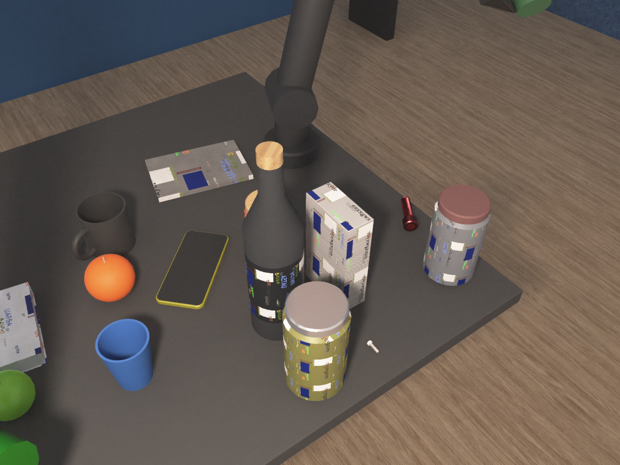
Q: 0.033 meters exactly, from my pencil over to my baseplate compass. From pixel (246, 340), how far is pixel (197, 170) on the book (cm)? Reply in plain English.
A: It comes to 39.1 cm.
